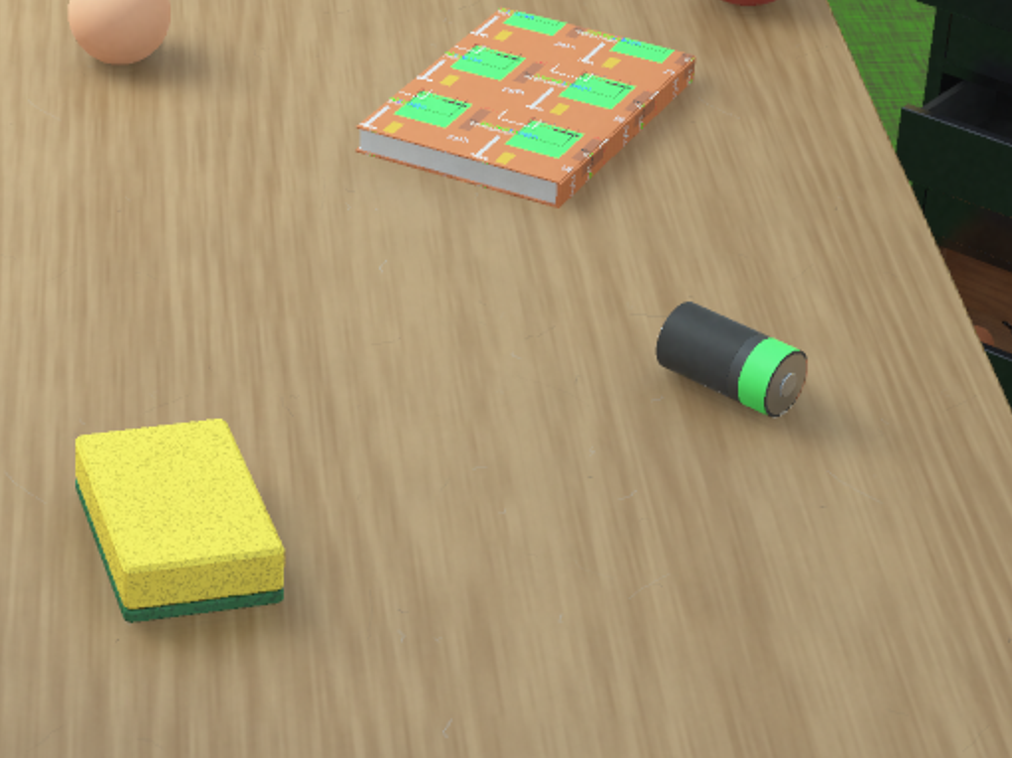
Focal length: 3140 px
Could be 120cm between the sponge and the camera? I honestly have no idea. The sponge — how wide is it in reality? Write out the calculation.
Depth ≈ 131.5 cm
Edge pixels: (92, 531), (265, 508)
Size in pixels = √((265 - 92)² + (531 - 508)²) = 175 px
Actual size = depth × size in pixels / focal length = 131.5 × 175 / 3140 = 7.3 cm
